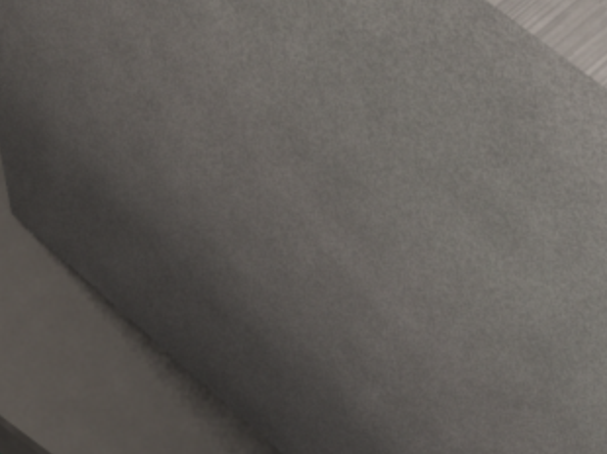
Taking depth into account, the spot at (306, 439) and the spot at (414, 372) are 102 millimetres apart.
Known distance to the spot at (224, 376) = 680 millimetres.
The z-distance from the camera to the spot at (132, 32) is 567 millimetres.
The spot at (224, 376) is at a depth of 680 millimetres.
